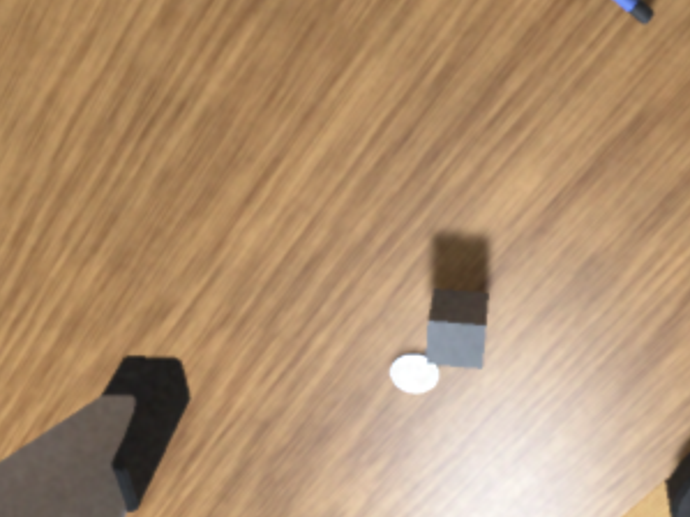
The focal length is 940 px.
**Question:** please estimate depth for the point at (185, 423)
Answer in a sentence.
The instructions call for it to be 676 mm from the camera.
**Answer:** The point at (185, 423) is at a depth of 545 mm.

